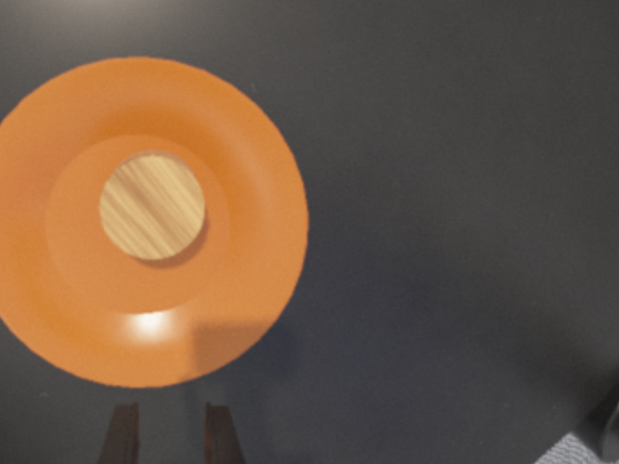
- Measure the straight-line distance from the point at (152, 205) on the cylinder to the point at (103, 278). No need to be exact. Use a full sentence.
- Measured point to point, the point at (152, 205) on the cylinder and the point at (103, 278) are 2in apart.
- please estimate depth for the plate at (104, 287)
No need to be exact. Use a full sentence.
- The camera sees the plate at (104, 287) at a depth of 9in.
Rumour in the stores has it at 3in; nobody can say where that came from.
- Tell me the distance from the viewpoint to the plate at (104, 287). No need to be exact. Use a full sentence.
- Seen from the camera, the plate at (104, 287) lies at a depth of 9in.
